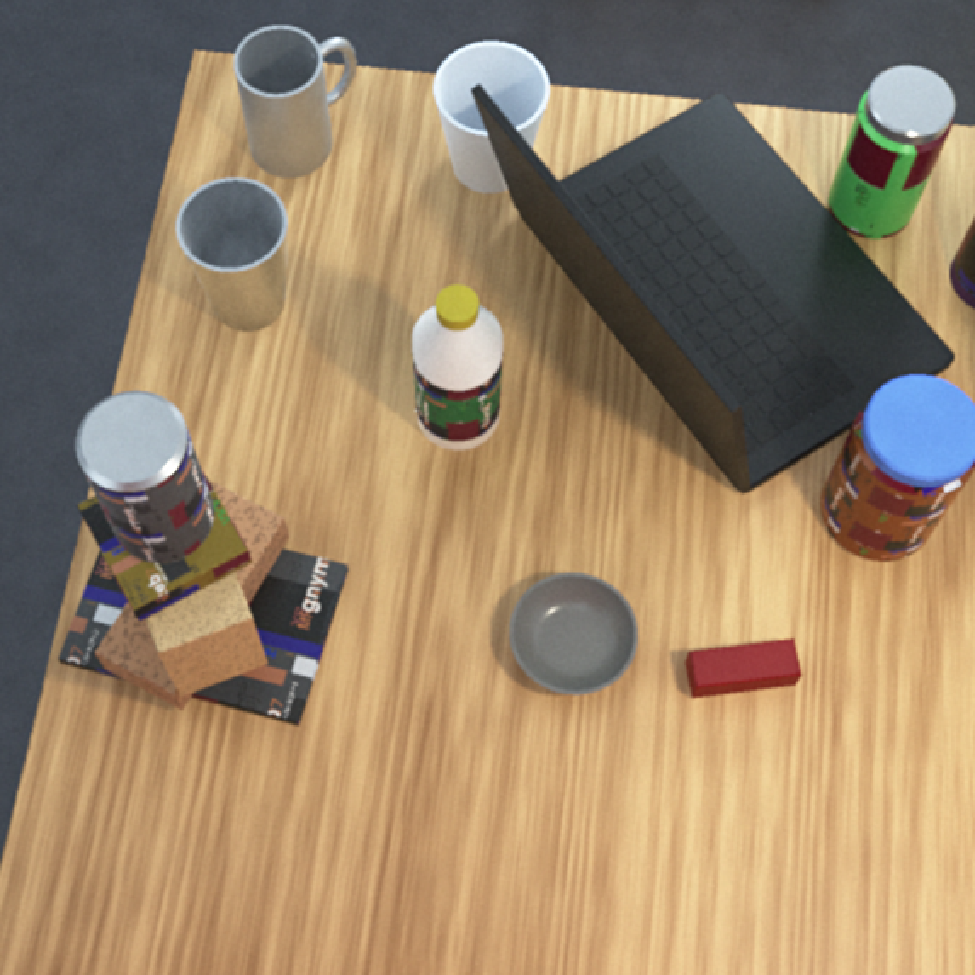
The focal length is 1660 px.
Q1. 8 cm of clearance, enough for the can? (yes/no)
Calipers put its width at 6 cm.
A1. Yes

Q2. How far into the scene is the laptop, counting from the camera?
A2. Approx. 126 cm

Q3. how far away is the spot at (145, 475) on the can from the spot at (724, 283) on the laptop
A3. Approx. 54 cm

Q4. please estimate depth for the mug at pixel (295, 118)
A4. Approx. 125 cm

